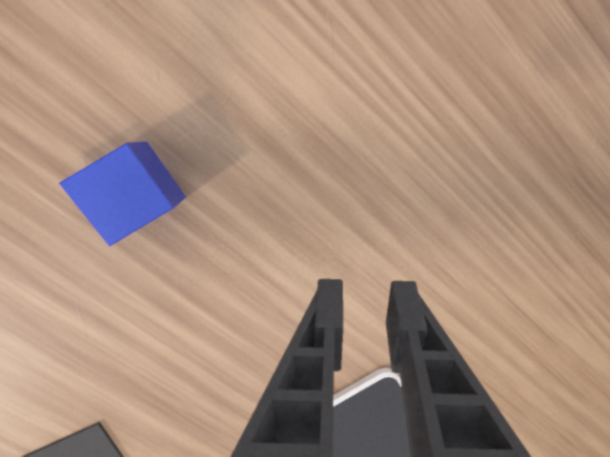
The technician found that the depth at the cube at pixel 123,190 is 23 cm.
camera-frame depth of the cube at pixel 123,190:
23 cm
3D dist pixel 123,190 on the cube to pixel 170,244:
6.2 cm
